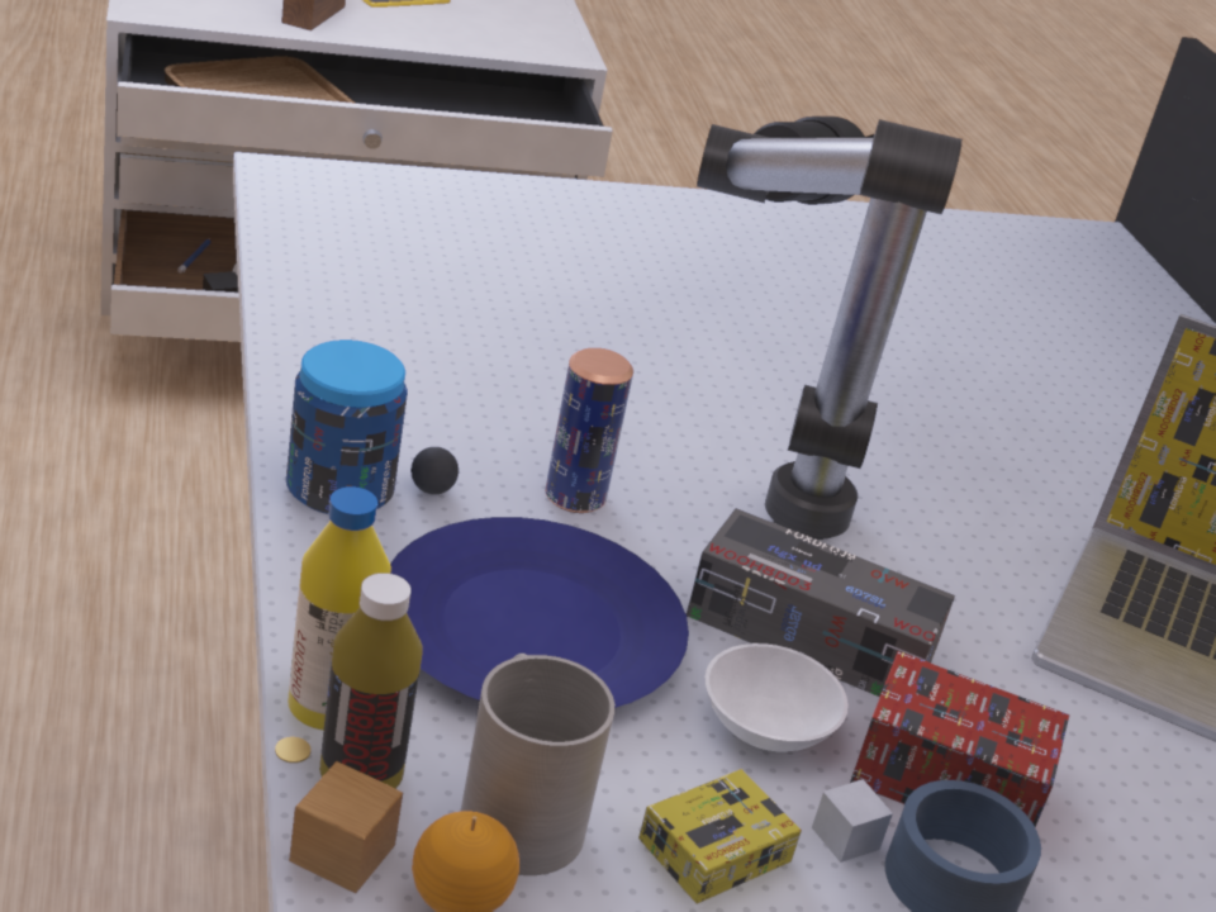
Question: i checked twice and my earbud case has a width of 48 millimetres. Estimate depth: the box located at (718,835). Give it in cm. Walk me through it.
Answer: Real size ~ 8.8 cm
Edge pixels: (658, 861), (778, 807)
Size in the image = sqrt((778 - 658)**2 + (861 - 807)**2) = 132 px
Focal length ~ 1750 px
Distance = focal length * real size / size in the image = 1750 * 8.8 / 132 = 116.7 cm
